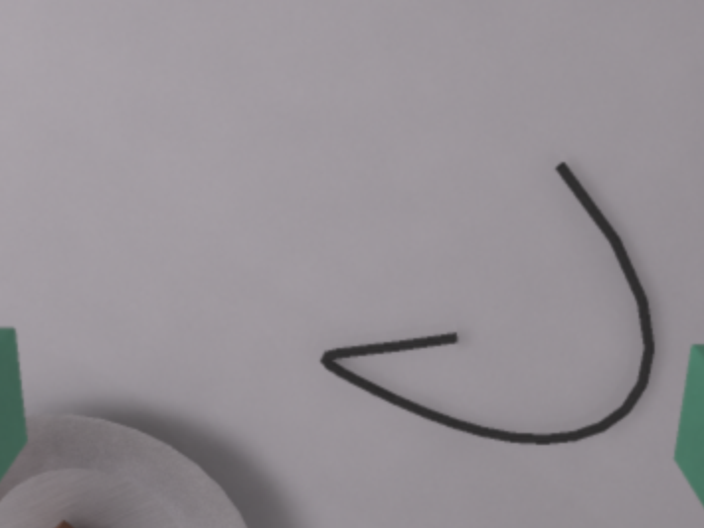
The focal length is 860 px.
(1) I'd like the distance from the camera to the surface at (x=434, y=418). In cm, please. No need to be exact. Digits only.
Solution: 36
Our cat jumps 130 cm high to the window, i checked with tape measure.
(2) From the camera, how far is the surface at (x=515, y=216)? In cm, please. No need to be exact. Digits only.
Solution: 34
